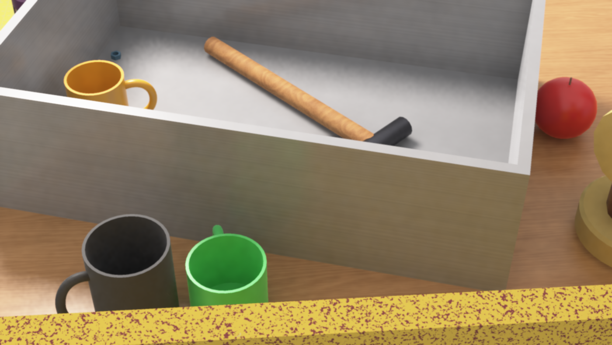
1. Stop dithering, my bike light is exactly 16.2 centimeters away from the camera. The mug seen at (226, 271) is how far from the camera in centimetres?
approx. 100.7 centimeters
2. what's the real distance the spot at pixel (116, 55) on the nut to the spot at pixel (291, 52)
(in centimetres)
approx. 24.4 centimeters
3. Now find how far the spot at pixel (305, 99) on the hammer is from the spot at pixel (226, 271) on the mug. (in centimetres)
approx. 30.3 centimeters
